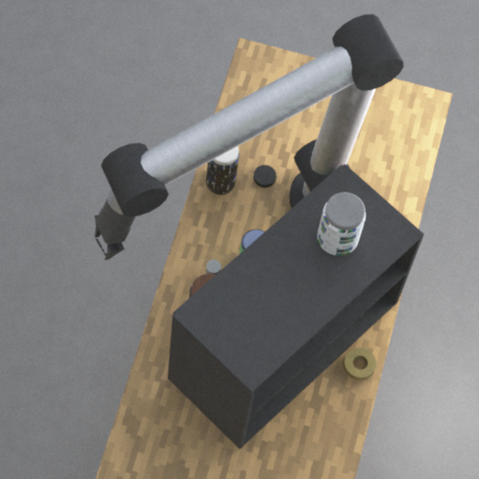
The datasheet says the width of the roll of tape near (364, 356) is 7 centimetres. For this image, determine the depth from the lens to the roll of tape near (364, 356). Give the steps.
Actual span ≈ 7.0 cm (given)
Edges: (344, 359), (375, 369)
Span in the image = sqrt((375 - 344)^2 + (369 - 359)^2) = 33 px
Focal length ≈ 1650 px
Distance from the camera = focal length * actual span / span in the image = 1650 * 7.0 / 33 = 350.0 cm
